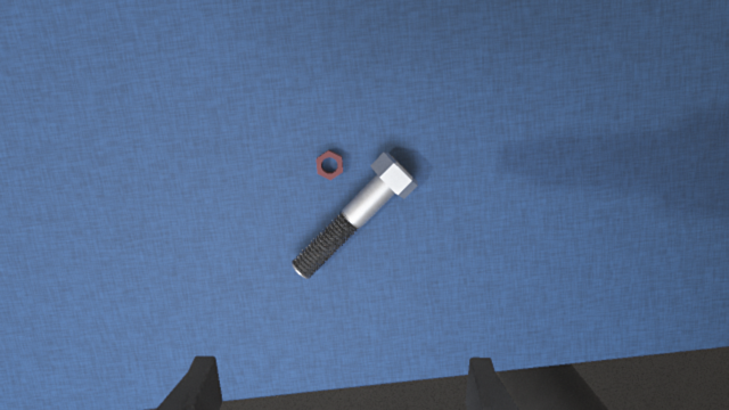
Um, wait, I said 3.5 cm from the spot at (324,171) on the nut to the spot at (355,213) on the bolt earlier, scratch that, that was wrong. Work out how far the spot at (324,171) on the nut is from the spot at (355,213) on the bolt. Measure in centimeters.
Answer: 4.1
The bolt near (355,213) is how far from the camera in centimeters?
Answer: 36.4
